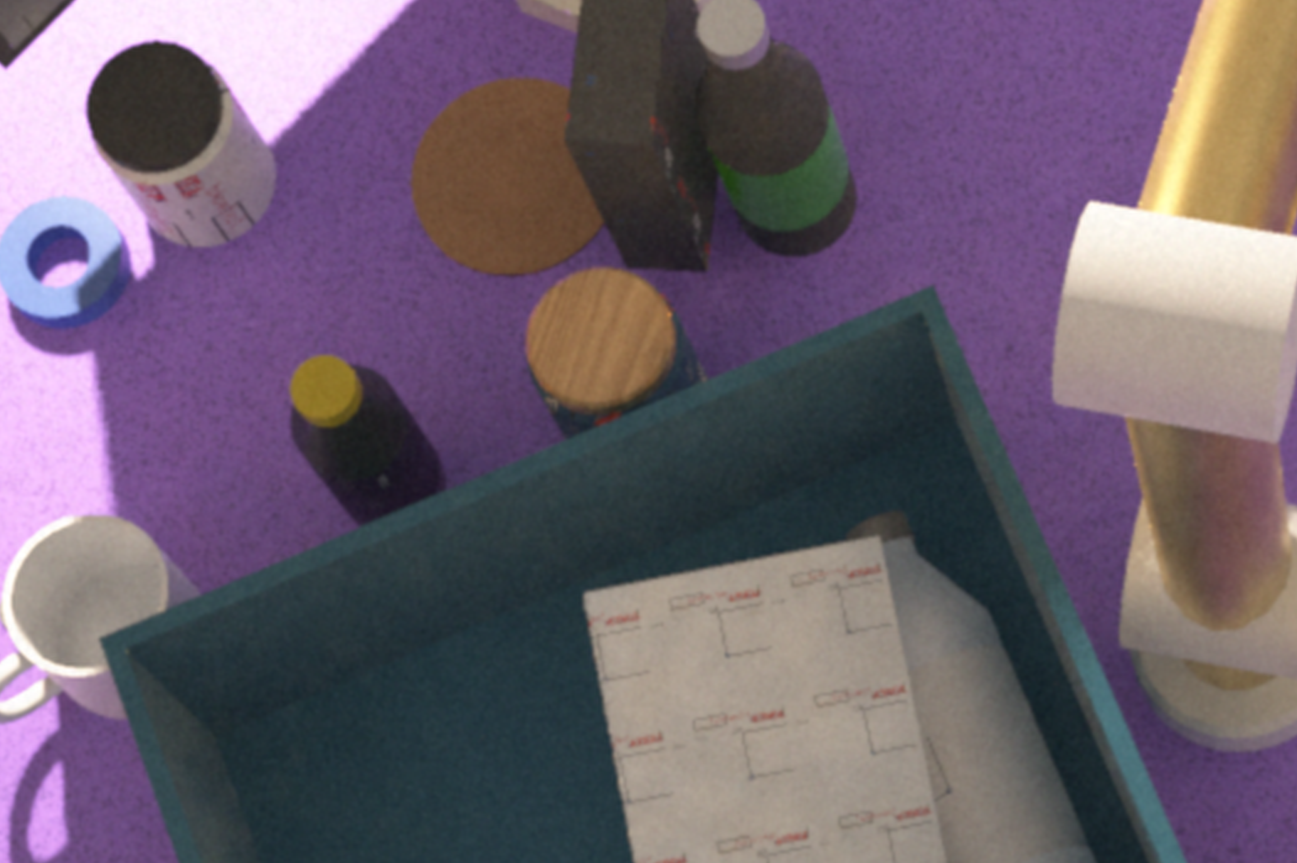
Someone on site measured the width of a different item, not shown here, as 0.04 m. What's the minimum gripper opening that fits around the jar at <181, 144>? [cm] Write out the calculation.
Distance from the camera: about 229.5 cm
Opposite edges: (118, 184), (239, 103)
Size in pixels = sqrt((239 - 118)^2 + (184 - 103)^2) = 146 px
Focal length: about 4840 px
True size = distance from the camera * size in pixels / focal length = 229.5 * 146 / 4840 = 6.9 cm
